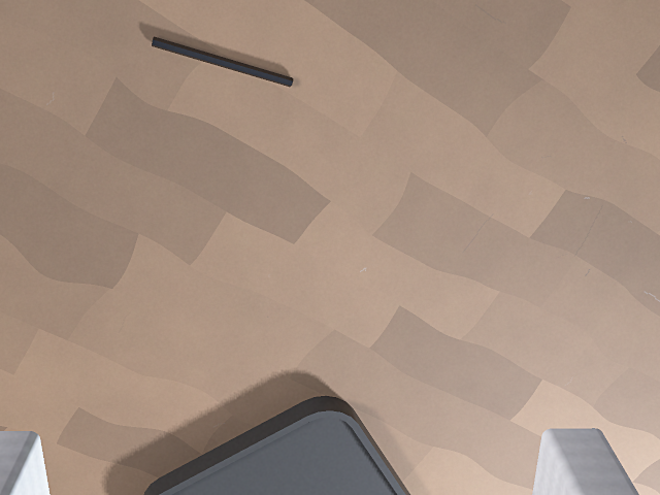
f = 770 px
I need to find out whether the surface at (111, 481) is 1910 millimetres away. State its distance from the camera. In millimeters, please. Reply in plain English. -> 466 millimetres, roughly.
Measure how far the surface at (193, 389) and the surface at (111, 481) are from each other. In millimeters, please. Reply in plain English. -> About 83 millimetres, straight-line.
